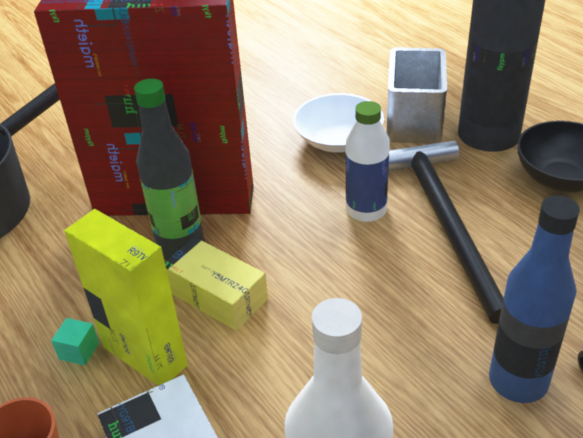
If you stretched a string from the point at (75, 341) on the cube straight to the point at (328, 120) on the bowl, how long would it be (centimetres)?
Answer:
50.8 centimetres
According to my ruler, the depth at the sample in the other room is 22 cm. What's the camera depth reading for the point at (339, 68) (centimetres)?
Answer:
124.8 centimetres
